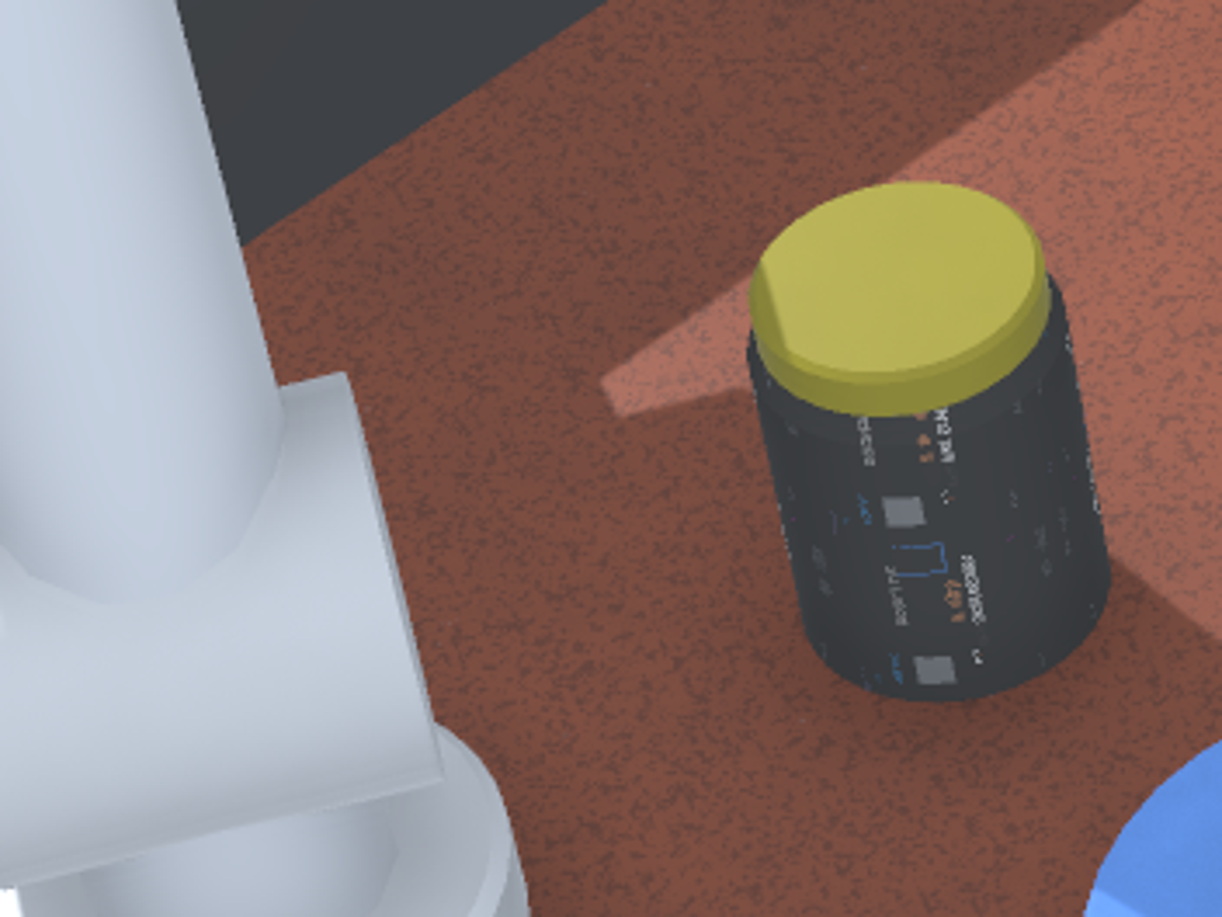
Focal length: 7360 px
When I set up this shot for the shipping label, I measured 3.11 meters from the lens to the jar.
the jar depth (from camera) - 3.11 meters.
